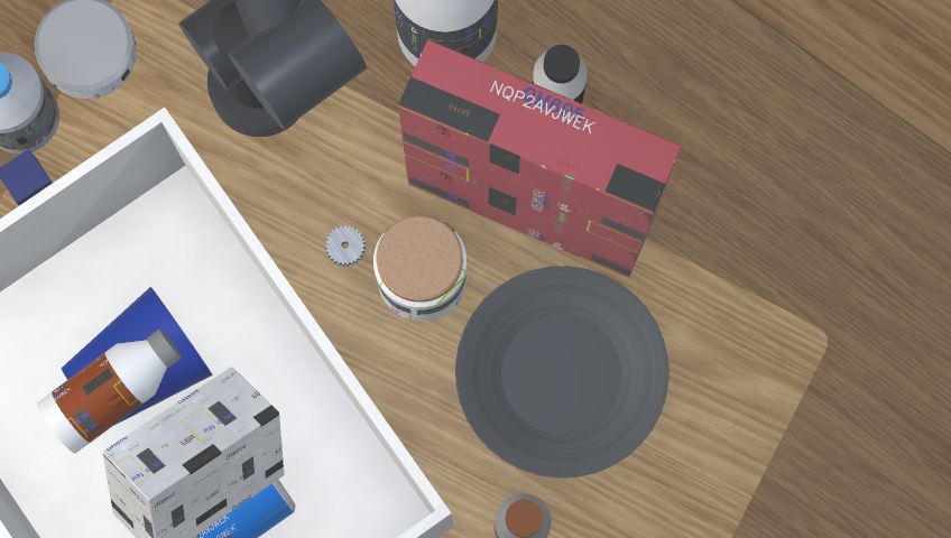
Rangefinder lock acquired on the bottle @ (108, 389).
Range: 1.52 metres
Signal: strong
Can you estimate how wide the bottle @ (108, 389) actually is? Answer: 0.04 metres
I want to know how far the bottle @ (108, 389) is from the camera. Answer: 1.52 metres
